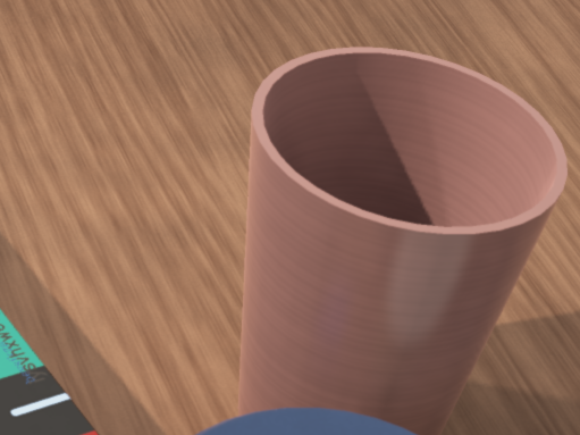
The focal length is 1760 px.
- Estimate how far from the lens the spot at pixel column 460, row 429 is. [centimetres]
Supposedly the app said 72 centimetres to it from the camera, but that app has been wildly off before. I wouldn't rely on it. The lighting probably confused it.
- 55.5 centimetres
